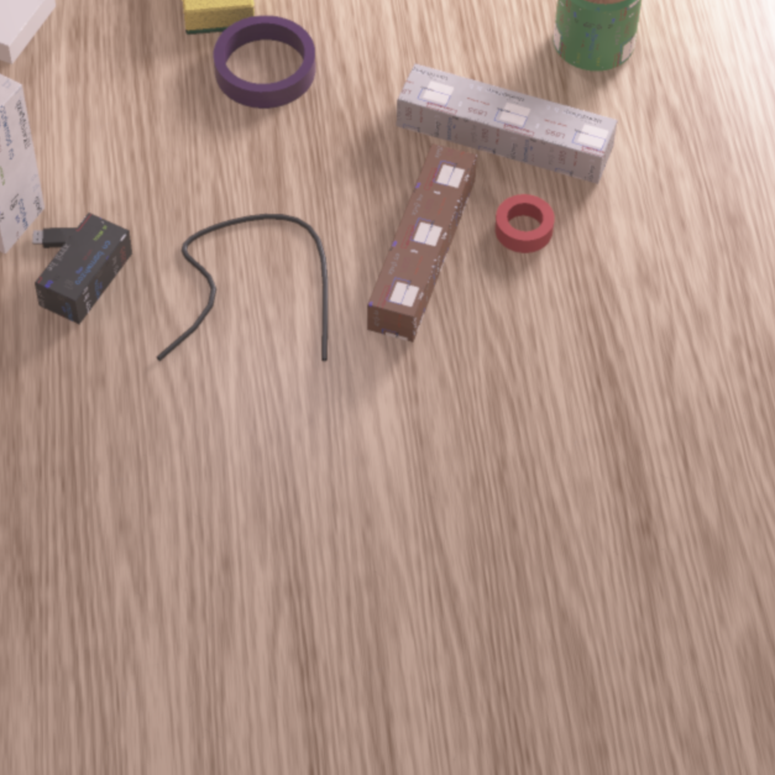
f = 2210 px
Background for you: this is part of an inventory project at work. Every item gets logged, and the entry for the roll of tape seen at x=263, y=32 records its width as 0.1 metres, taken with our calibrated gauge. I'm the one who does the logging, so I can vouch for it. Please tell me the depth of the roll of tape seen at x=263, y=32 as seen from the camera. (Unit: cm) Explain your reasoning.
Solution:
Real span ≈ 10.0 cm, as given
Opposite edges: (214, 61), (314, 61)
Span in pixels = 314 - 214 = 100 px
Distance = focal length · real span / span in pixels = 2210 · 10.0 / 100 = 221.0 cm
